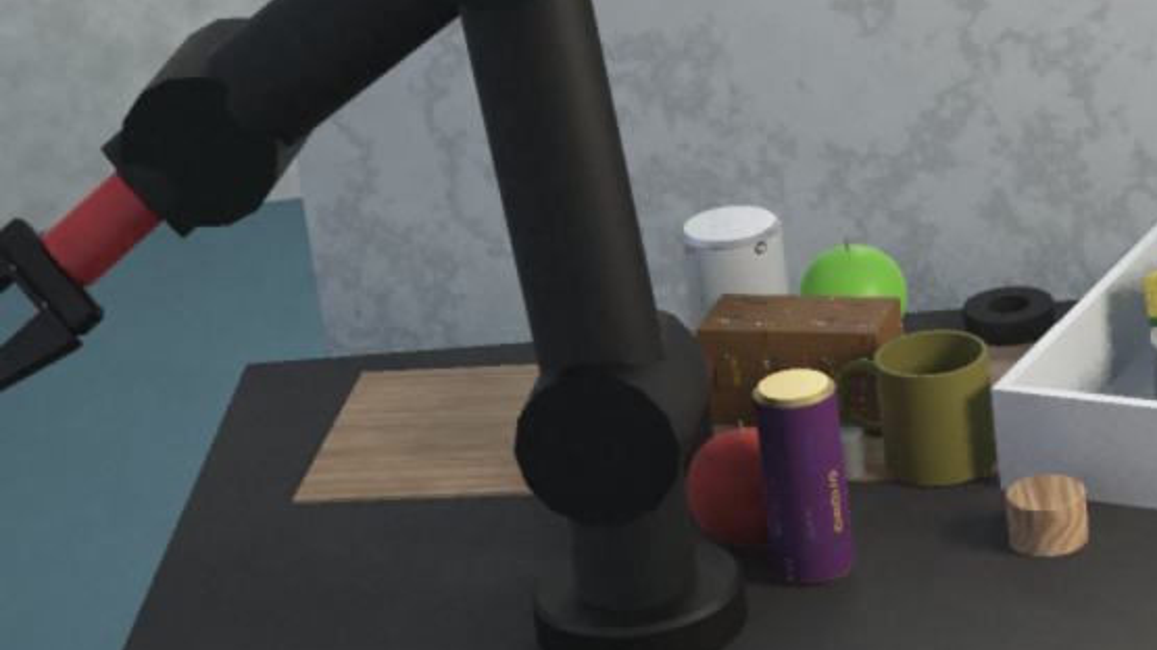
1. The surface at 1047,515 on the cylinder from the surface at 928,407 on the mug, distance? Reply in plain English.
Looks like 0.14 metres.
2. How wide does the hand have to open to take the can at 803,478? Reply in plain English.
Close to 0.05 metres.
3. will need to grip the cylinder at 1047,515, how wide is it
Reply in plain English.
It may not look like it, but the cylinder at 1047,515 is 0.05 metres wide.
No need to estimate: it's 0.05 metres.
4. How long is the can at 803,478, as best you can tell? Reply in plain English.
It's 0.14 metres long.
